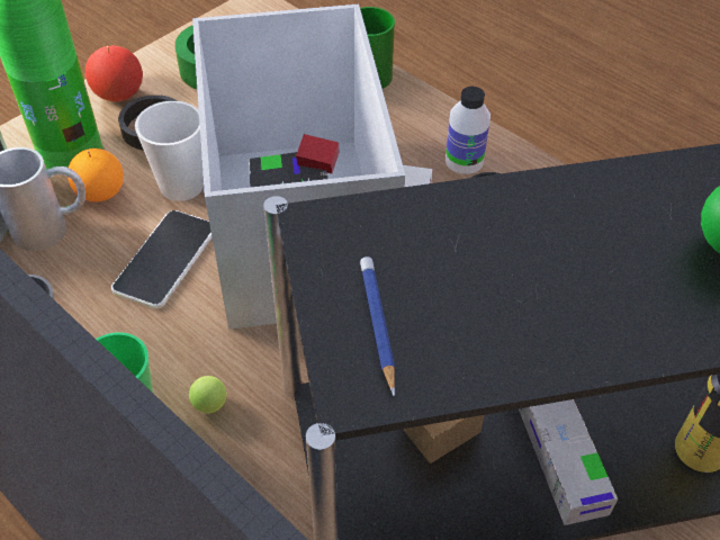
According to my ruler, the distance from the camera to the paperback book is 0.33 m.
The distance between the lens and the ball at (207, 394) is 0.95 m.
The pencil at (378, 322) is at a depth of 0.68 m.
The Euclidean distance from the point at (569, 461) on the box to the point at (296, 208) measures 0.38 m.
